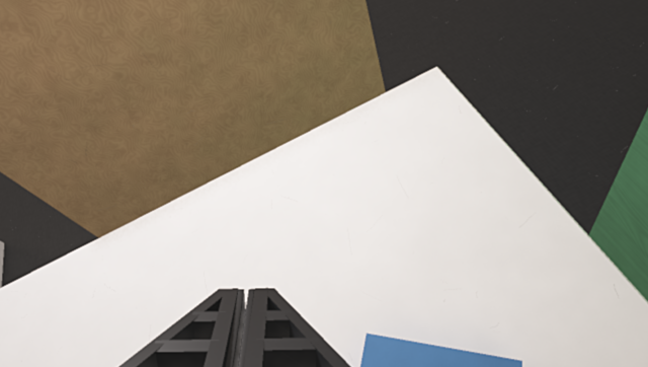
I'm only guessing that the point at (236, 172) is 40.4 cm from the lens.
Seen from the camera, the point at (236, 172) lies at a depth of 49.7 cm.
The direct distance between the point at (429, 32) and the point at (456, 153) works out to 150.1 cm.
